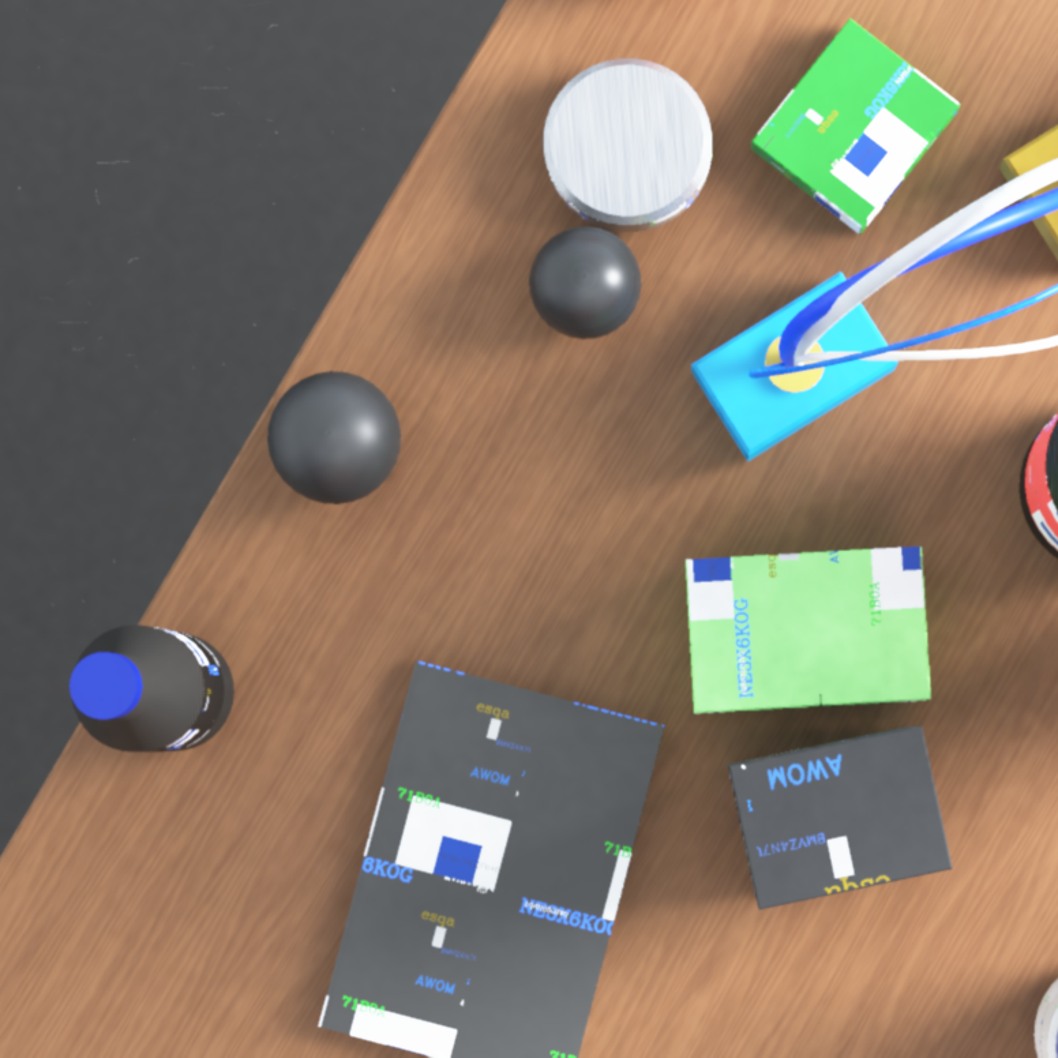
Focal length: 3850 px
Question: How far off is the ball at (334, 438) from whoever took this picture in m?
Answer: Roughly 1.9 m.

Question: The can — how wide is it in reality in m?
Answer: Roughly 0.08 m.

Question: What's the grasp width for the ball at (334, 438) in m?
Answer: Roughly 0.07 m.

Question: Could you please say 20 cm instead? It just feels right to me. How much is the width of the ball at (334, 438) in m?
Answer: Roughly 0.07 m.

